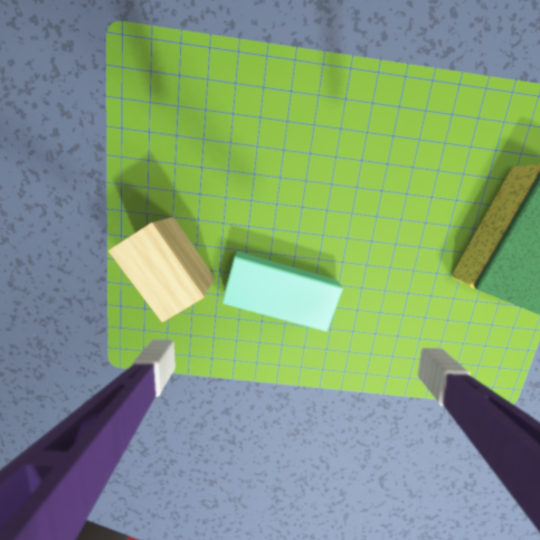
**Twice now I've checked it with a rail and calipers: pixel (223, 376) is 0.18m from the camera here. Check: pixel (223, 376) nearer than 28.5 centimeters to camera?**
yep

